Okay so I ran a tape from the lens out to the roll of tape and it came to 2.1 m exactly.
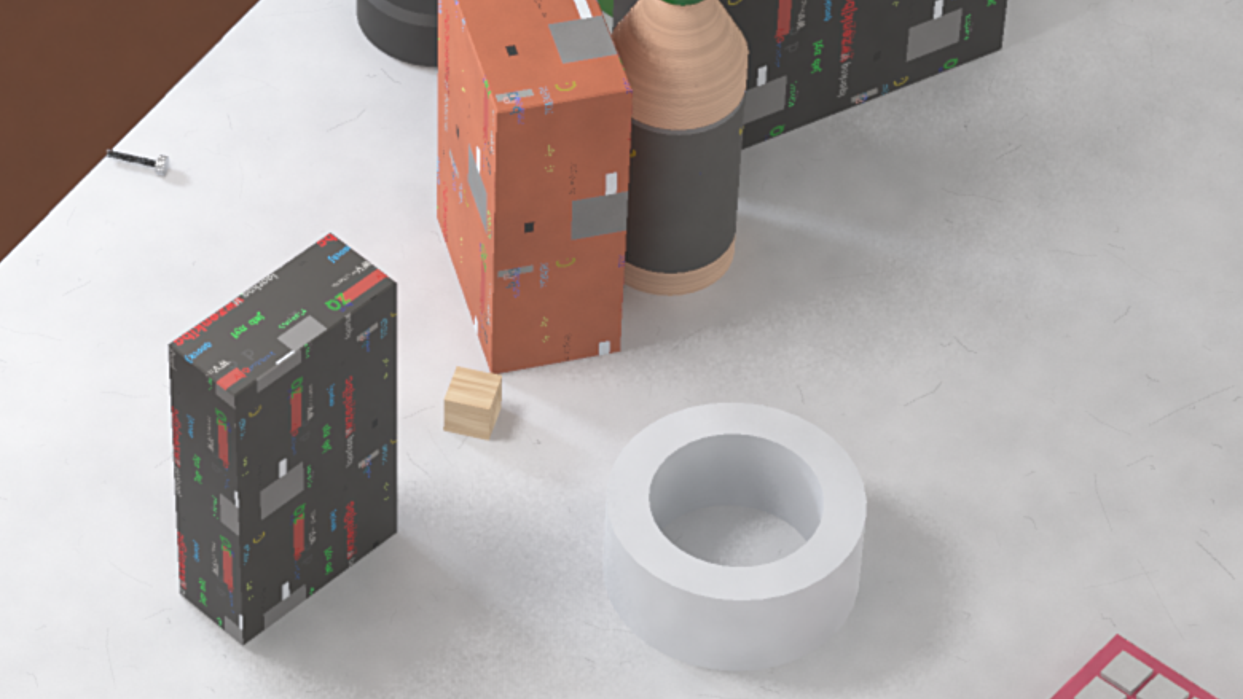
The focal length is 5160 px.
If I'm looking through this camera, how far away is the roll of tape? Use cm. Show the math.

Depth ≈ 210.0 cm (as stated)
So the depth is 210.0 cm.
